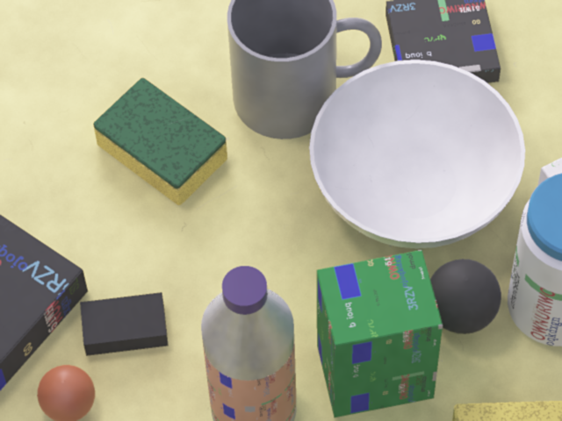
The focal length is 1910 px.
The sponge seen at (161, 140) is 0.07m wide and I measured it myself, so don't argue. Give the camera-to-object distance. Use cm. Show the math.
Actual size ≈ 7.0 cm (given)
Endpoints: (135, 173), (185, 107)
Apparent size = sqrt((185 - 135)^2 + (173 - 107)^2) = 83 px
Depth = focal length * actual size / apparent size = 1910 * 7.0 / 83 = 161.1 cm
